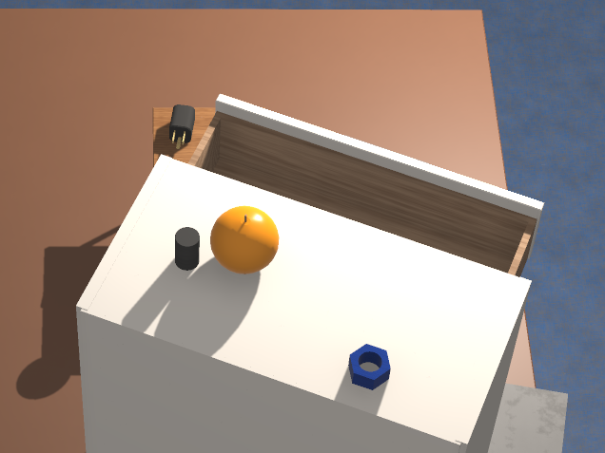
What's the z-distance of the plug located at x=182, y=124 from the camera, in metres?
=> 2.53 metres
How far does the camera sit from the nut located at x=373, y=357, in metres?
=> 2.04 metres
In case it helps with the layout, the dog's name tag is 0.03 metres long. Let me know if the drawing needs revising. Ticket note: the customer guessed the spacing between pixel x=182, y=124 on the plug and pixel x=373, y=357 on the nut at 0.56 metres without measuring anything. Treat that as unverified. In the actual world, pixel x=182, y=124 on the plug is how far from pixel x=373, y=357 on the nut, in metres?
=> 0.6 metres
